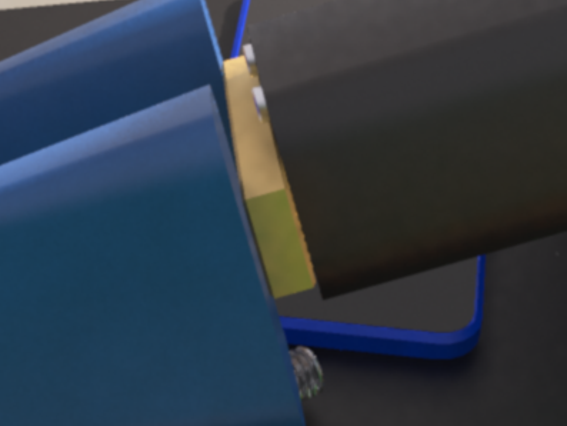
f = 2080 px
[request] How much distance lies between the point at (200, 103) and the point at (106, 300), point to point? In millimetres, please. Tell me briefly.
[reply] Just about 26 millimeters.
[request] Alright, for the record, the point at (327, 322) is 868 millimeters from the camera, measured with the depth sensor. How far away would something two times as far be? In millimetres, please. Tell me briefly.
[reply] Going by the figure you gave, it's 1736 millimeters.
